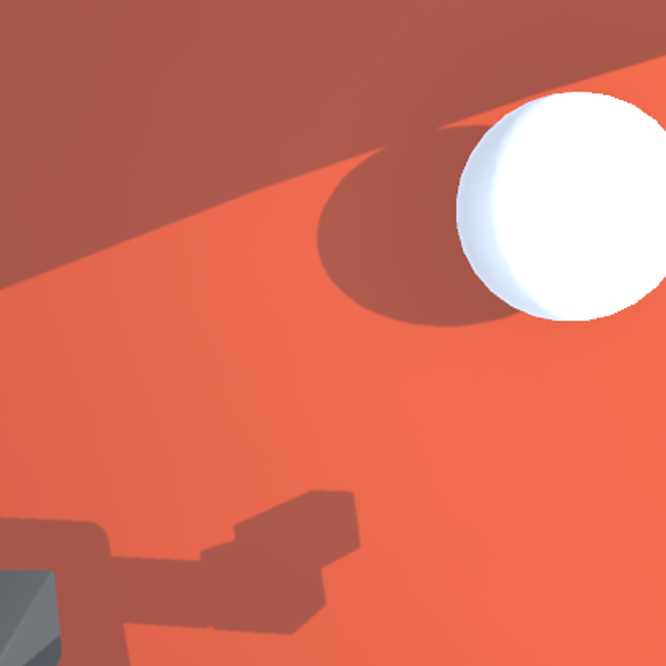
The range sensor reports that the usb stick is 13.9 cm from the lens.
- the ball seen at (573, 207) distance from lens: 14.4 cm
